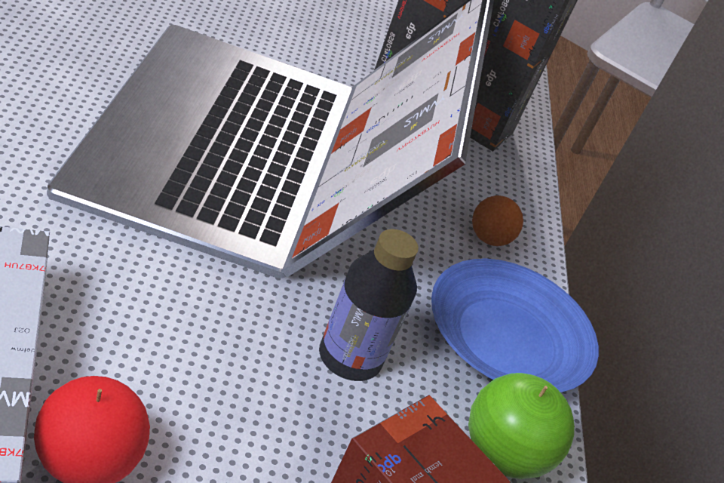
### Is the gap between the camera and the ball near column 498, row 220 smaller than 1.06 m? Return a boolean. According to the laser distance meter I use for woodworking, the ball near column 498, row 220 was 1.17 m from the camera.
False.

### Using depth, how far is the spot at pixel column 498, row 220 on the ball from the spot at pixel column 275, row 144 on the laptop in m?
0.3 m.

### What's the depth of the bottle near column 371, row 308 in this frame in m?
0.91 m.

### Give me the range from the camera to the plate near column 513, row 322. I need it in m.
1.11 m.

